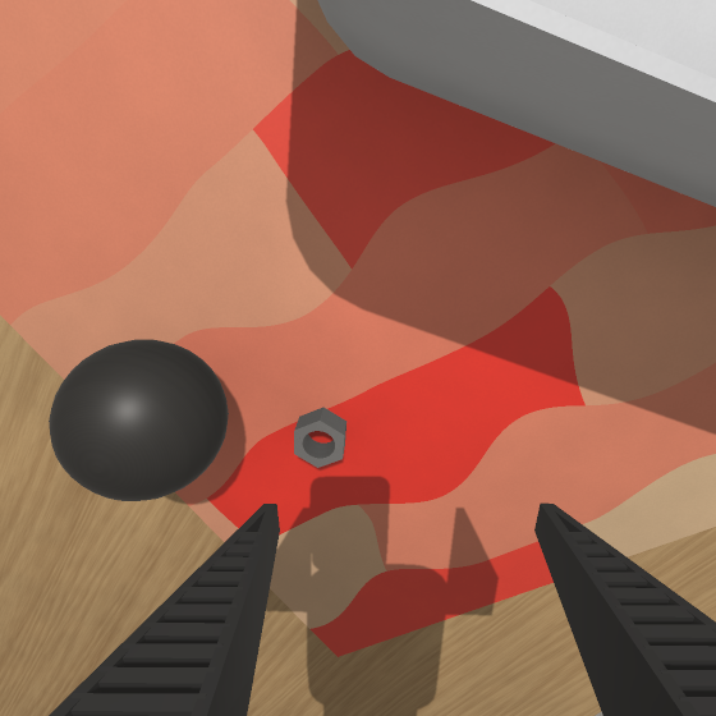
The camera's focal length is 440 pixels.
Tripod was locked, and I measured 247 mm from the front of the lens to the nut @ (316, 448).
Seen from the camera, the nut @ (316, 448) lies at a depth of 247 mm.
